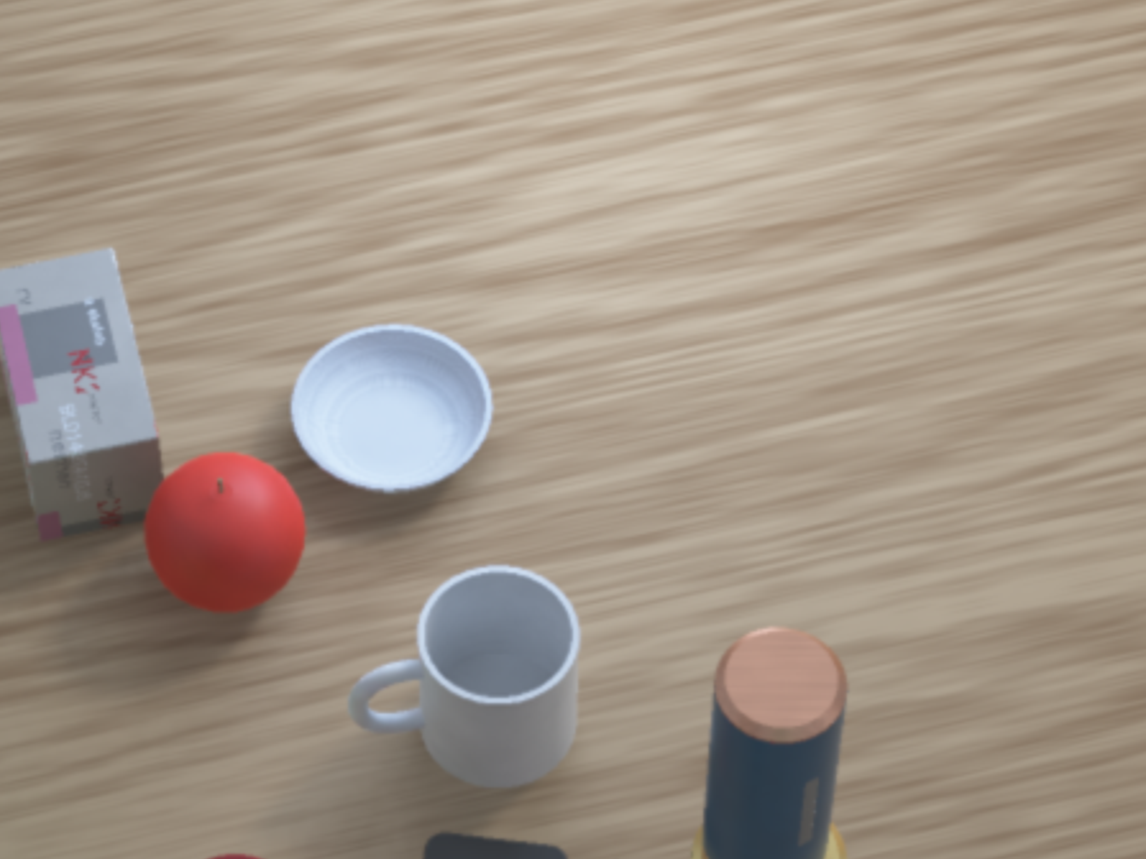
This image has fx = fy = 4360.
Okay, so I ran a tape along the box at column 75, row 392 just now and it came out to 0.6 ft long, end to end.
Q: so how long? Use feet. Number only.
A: 0.6
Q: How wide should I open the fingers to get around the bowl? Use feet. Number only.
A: 0.4
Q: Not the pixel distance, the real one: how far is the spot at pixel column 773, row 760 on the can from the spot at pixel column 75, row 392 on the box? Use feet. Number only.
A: 2.4
